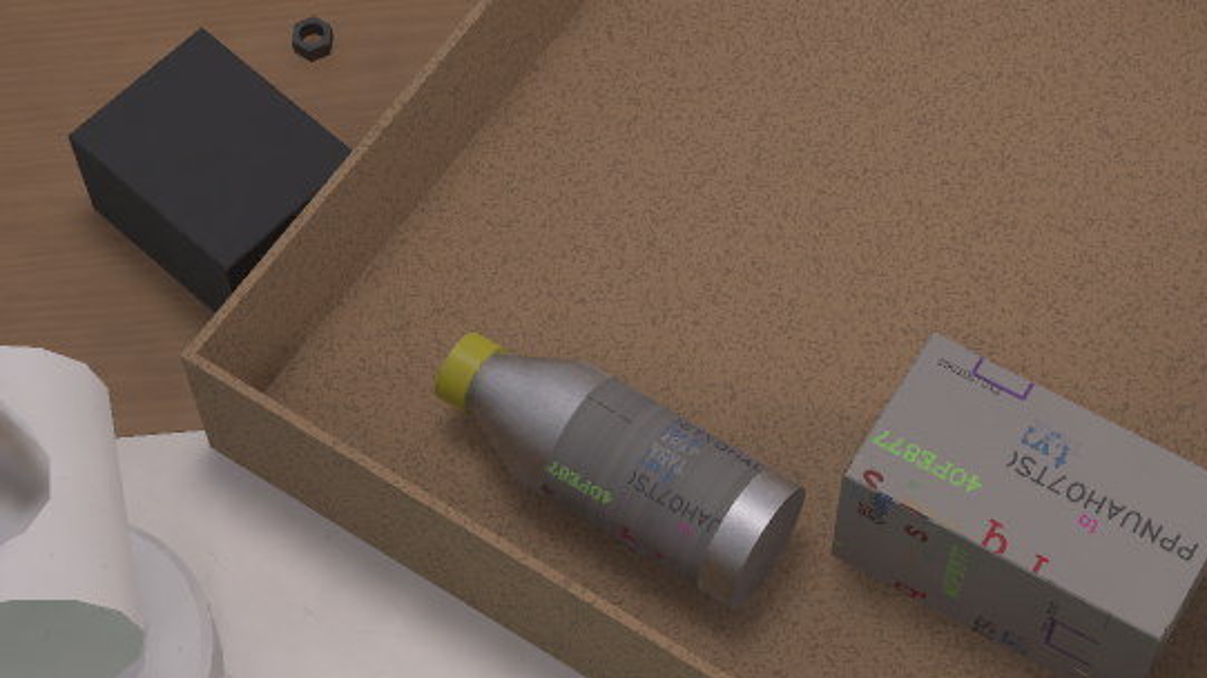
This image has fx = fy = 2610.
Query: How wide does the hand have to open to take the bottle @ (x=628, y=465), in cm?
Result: 5.2
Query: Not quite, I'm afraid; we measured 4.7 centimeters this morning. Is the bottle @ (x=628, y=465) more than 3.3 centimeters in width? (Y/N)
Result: Y
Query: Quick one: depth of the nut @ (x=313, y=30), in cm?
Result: 101.7
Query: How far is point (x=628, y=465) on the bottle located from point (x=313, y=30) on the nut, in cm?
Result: 25
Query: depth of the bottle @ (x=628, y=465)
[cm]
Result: 88.8
